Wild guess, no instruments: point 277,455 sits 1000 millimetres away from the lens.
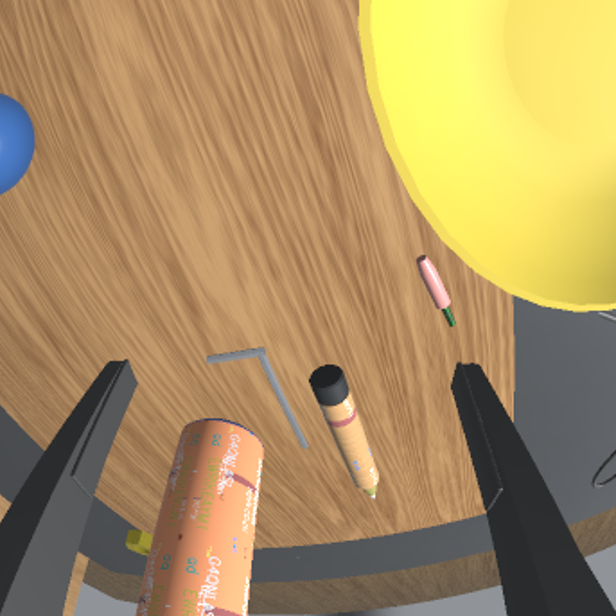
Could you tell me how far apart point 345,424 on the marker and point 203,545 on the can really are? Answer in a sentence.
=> Measured point to point, point 345,424 on the marker and point 203,545 on the can are 95 millimetres apart.
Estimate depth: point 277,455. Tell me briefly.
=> The depth of point 277,455 is 255 millimetres.
